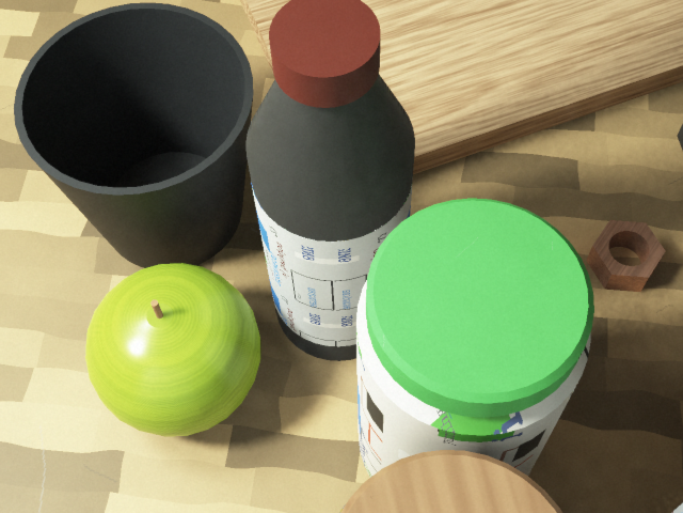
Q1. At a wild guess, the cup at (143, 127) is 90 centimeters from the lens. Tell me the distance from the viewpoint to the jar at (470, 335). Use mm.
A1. ~259 millimetres

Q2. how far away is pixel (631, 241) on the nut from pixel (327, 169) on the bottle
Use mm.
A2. ~181 millimetres

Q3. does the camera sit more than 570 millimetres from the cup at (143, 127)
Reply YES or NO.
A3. NO

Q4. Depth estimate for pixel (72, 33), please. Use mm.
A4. ~374 millimetres

